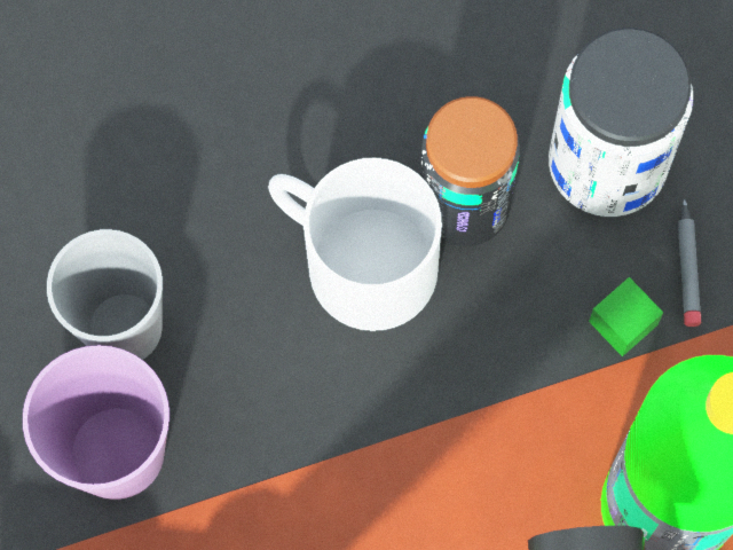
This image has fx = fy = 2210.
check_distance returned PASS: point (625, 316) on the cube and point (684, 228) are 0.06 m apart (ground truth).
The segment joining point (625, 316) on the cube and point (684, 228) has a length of 0.06 m.
